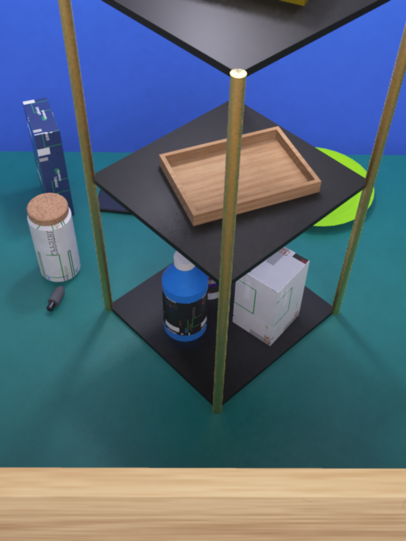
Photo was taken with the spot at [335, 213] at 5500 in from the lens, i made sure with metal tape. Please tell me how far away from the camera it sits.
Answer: About 46.5 in, going by the photo. Is 5500 in a typo?
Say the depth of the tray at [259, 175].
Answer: 33.1 in
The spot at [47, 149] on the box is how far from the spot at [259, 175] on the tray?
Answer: 15.3 in
